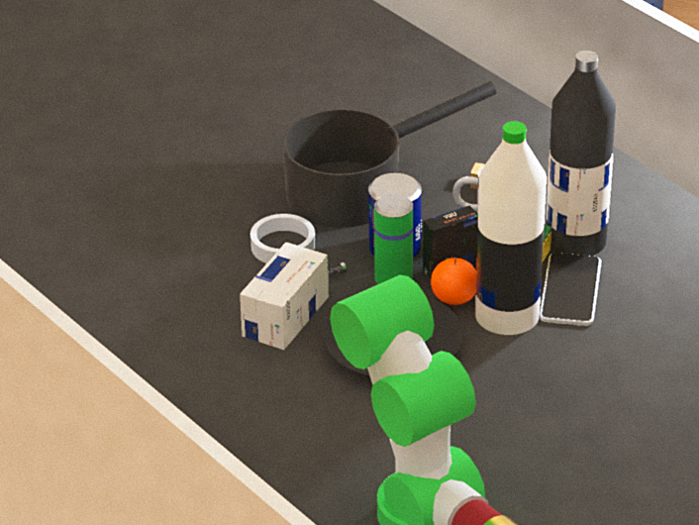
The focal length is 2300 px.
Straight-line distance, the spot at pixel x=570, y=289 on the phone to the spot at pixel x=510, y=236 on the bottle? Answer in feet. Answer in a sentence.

The vector from the spot at pixel x=570, y=289 on the phone to the spot at pixel x=510, y=236 on the bottle has a length of 0.7 ft.

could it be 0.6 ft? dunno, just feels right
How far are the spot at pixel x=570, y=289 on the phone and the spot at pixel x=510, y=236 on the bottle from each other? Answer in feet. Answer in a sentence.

Taking depth into account, the spot at pixel x=570, y=289 on the phone and the spot at pixel x=510, y=236 on the bottle are 0.7 ft apart.

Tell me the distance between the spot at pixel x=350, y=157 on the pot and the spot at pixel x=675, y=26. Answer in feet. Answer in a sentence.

As the crow flies, the spot at pixel x=350, y=157 on the pot to the spot at pixel x=675, y=26 is 1.7 ft.

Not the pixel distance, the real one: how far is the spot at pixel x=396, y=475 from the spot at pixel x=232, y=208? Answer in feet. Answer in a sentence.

The distance from the spot at pixel x=396, y=475 to the spot at pixel x=232, y=208 is 2.4 ft.

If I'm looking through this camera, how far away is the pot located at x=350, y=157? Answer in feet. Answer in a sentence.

The camera depth at the pot located at x=350, y=157 is 11.3 ft.

